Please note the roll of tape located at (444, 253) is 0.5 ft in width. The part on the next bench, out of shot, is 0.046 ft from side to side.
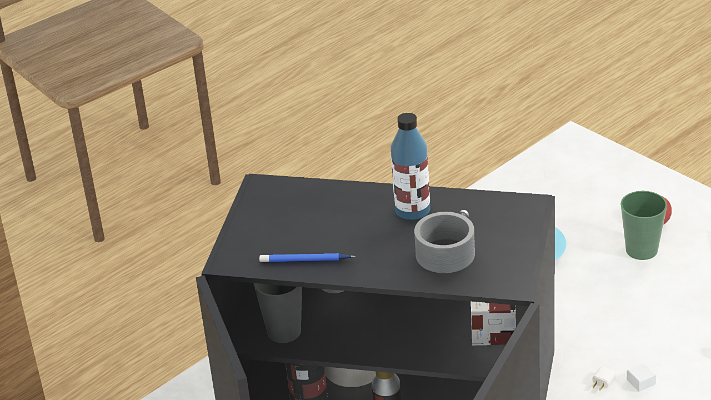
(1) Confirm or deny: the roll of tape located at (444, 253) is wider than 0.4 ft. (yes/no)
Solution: yes
